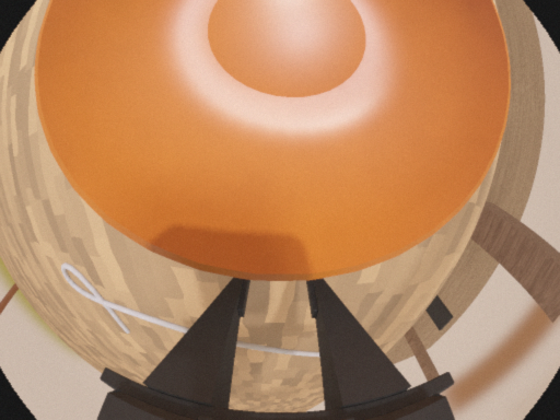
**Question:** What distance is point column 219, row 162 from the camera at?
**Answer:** Looks like 7.7 cm.

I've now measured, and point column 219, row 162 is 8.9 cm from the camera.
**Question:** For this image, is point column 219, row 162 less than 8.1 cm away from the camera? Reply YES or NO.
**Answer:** NO

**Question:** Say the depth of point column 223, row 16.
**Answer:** The depth is 7.1 cm.

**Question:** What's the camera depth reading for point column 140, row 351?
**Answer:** 22.9 cm.

